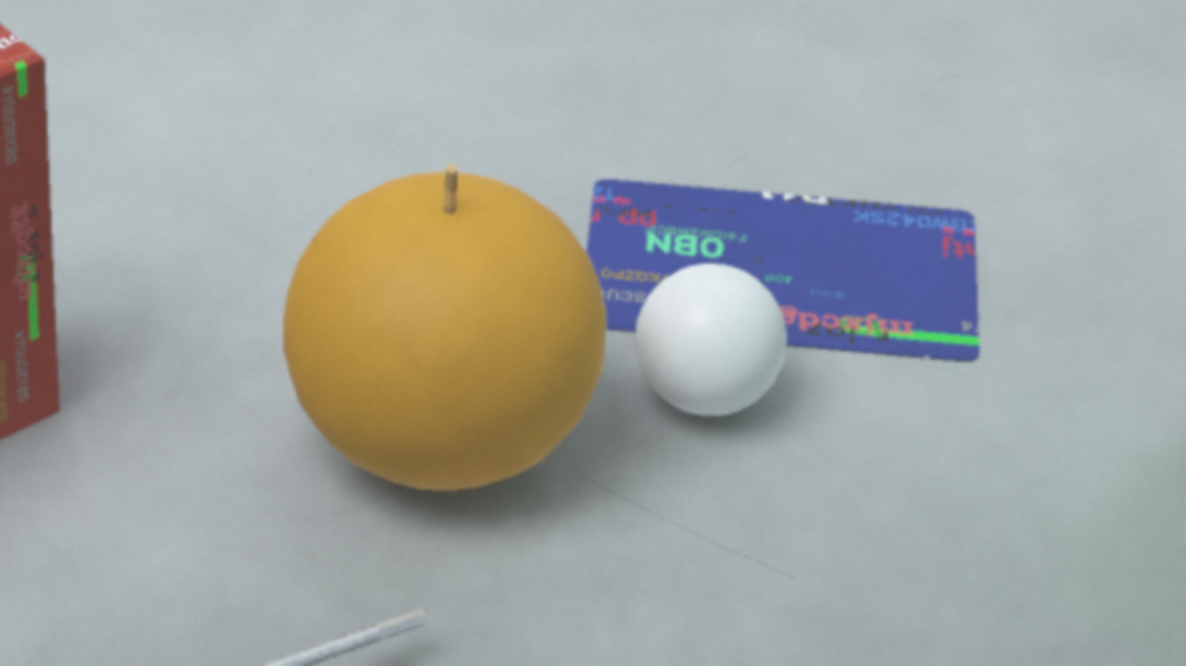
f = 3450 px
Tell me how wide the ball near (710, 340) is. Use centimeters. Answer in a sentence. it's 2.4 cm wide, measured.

The width across the ball near (710, 340) works out to 2.4 centimetres.

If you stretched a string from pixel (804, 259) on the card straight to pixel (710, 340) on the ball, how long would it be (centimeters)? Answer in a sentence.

Measured in 3D, the distance from pixel (804, 259) on the card to pixel (710, 340) on the ball is 5.6 centimetres.

